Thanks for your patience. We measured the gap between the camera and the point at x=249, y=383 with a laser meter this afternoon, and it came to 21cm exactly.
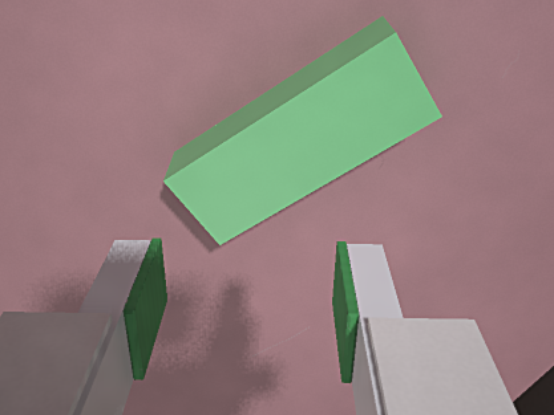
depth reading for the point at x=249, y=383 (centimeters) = 21
